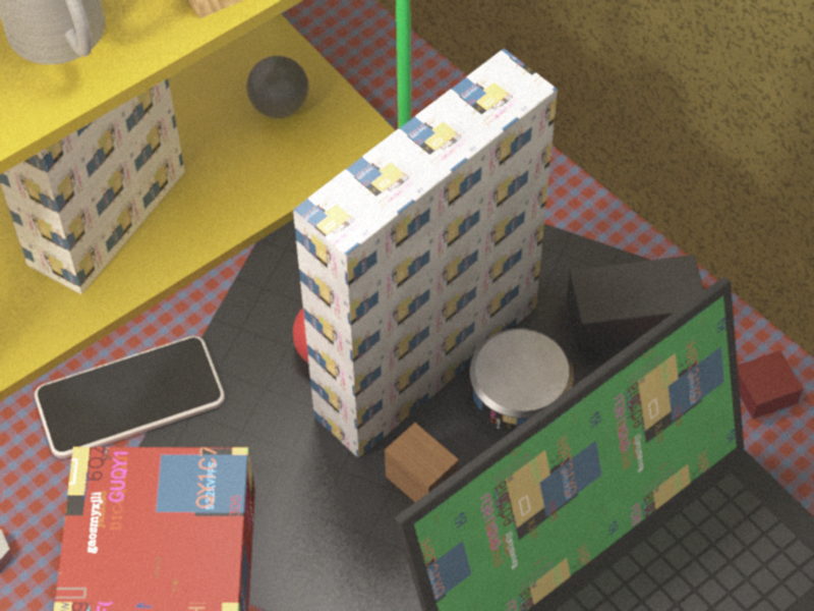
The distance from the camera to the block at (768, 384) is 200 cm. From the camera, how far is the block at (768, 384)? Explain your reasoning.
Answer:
Depth ≈ 200.0 cm, as given
So the depth is 200.0 cm.
